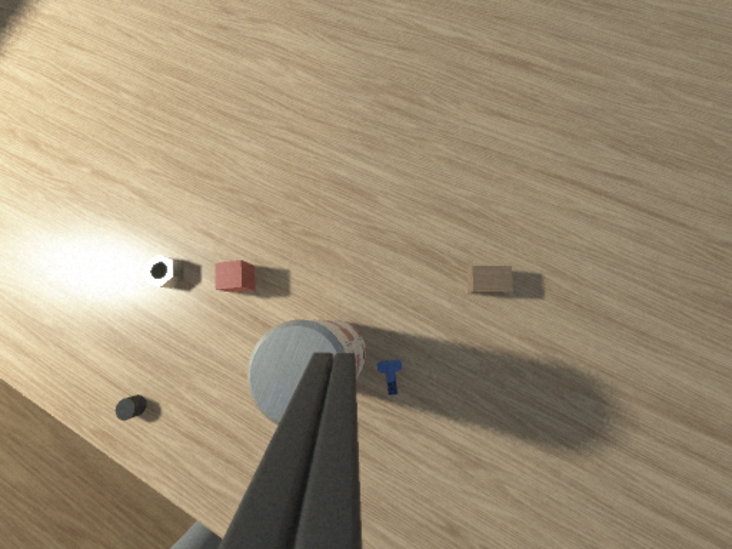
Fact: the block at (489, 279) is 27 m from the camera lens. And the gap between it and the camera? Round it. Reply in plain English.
Roughly 27 centimeters. The 27 m figure must have the wrong number or unit.

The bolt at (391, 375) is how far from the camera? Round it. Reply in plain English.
27 centimeters, roughly.

